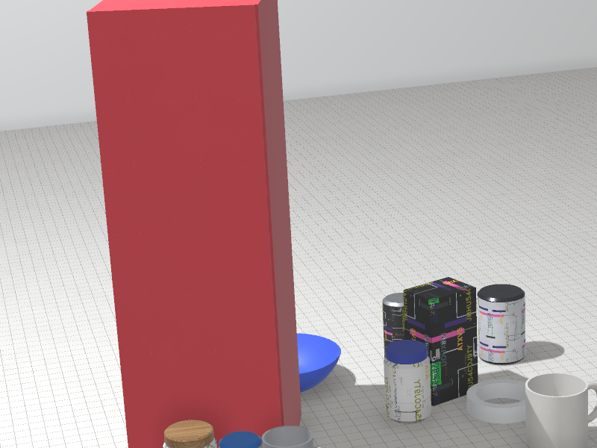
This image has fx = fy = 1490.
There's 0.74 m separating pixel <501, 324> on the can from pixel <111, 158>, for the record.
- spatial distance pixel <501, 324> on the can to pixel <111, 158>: 0.74 m
